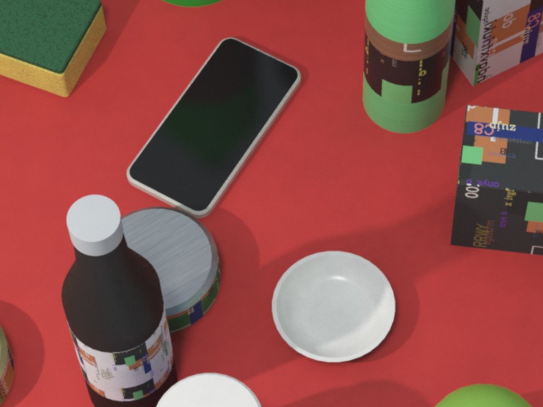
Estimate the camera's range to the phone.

1.302 m

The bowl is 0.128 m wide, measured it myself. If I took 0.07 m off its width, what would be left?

0.058 m

